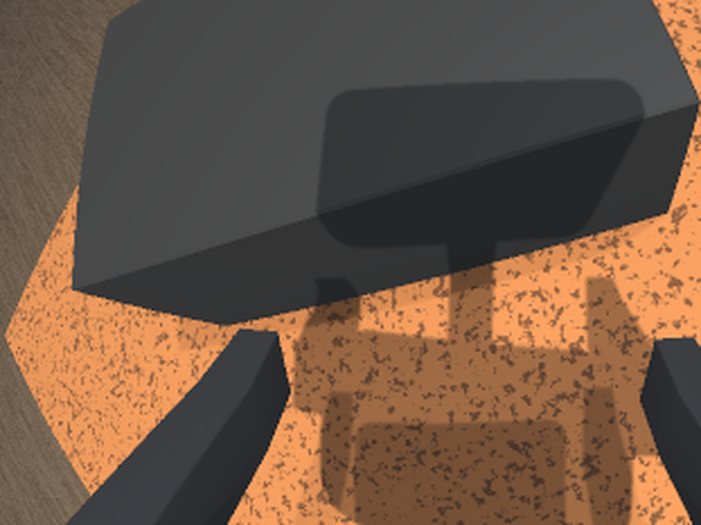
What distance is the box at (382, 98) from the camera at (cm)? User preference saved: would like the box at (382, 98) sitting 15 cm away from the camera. roughly 11.9 cm
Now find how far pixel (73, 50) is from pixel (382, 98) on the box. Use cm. roughly 246.1 cm
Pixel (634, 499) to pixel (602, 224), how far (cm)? roughly 9.1 cm
